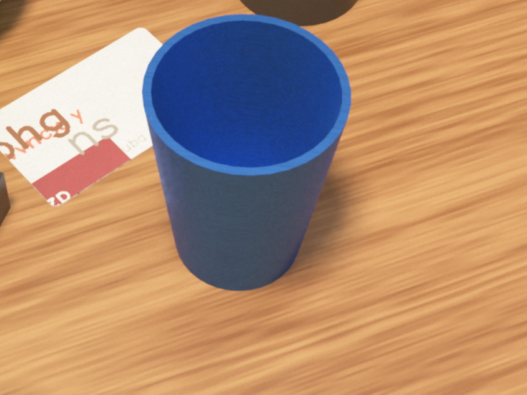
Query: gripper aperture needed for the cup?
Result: Roughly 6.5 centimeters
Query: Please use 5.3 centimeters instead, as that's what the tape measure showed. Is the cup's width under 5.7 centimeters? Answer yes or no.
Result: Yes
